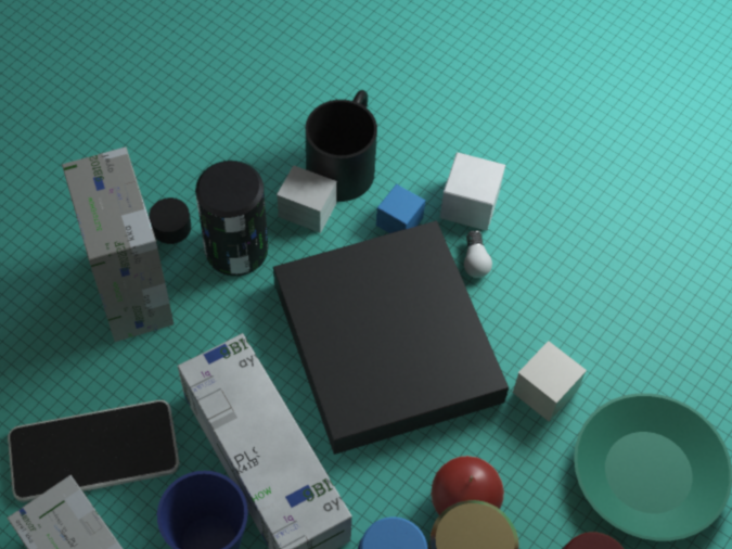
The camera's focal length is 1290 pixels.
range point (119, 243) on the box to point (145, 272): 53mm
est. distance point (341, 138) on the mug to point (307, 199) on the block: 106mm
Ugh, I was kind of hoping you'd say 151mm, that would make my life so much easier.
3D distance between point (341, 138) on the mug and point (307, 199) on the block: 106mm
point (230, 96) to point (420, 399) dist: 436mm
